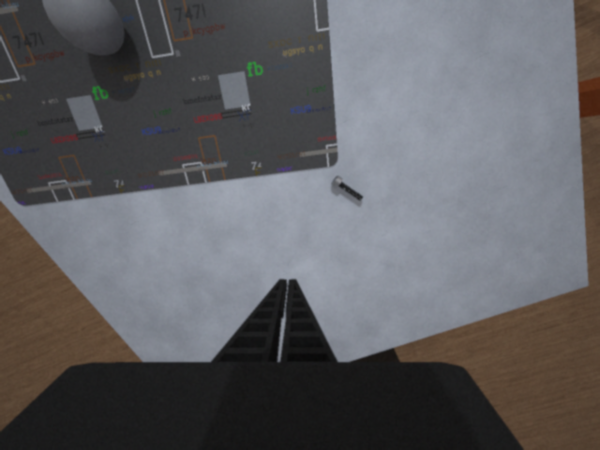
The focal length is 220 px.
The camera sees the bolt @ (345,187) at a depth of 0.28 metres.
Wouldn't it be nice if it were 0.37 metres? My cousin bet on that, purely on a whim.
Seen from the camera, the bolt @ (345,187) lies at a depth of 0.28 metres.
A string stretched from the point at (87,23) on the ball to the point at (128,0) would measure 0.065 metres.
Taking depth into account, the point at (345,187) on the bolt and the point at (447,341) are 1.803 metres apart.
